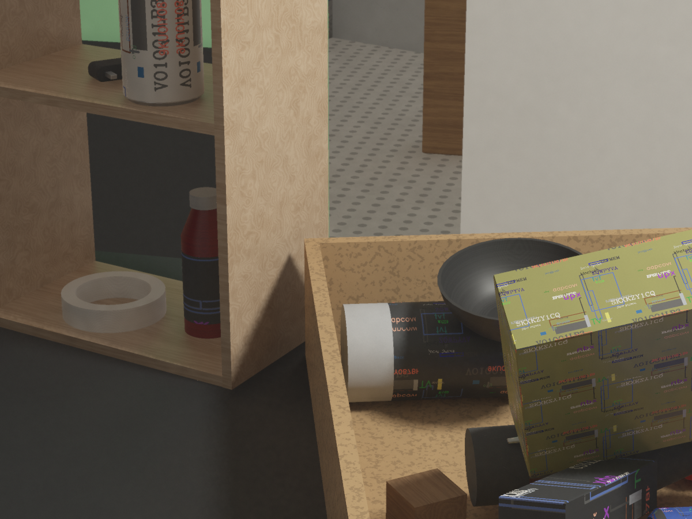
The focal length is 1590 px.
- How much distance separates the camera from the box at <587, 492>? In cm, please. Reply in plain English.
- Maybe 103.7 cm.
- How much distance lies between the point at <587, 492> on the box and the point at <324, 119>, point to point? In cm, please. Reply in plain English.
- Close to 58.7 cm.
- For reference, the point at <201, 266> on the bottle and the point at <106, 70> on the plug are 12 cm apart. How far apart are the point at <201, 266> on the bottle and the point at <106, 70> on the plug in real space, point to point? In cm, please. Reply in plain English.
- Straight line: 12 cm.
